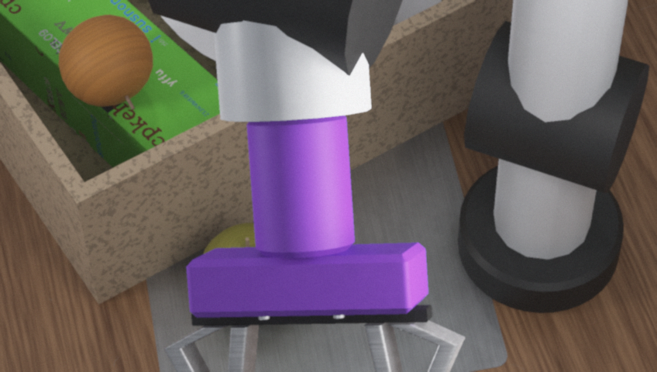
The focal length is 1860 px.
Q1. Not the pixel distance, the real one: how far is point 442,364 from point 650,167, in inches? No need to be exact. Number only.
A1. 23

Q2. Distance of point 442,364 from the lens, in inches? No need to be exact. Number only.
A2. 32

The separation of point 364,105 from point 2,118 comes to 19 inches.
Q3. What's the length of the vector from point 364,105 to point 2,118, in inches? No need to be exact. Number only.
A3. 19

